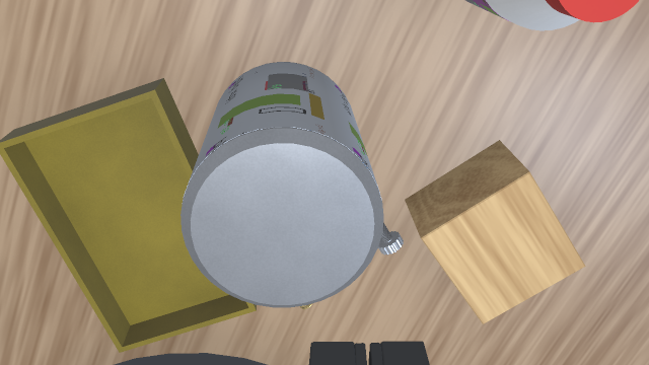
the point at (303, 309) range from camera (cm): 36.2
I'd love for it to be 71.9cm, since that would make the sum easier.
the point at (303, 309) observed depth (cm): 36.2
